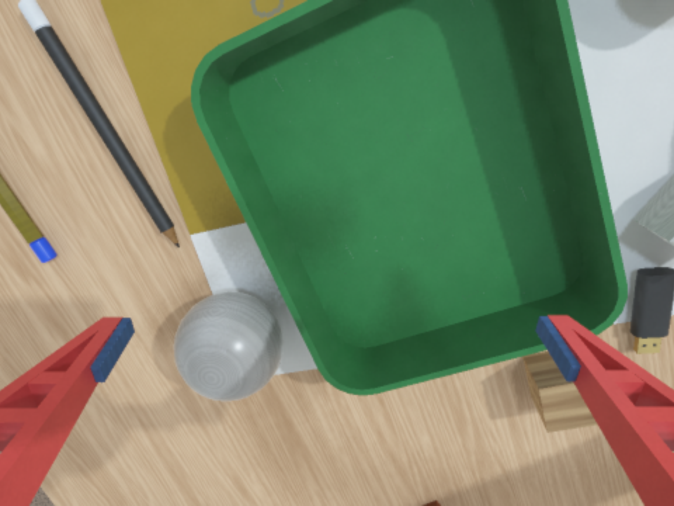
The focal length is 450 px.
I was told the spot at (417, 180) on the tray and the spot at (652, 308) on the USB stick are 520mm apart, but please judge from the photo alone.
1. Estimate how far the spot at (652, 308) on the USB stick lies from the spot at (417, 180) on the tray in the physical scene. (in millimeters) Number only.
145
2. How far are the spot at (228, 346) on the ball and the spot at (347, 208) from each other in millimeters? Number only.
97
